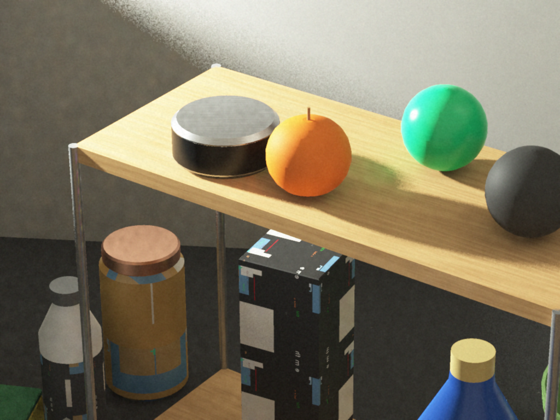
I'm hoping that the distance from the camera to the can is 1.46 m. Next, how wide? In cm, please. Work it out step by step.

Distance from the camera ≈ 146.4 cm
Endpoints: (171, 137), (269, 137)
Size in the image = 269 − 171 = 98 px
Focal length ≈ 1900 px
Physical size = distance from the camera × size in the image / focal length = 146.4 × 98 / 1900 = 7.6 cm
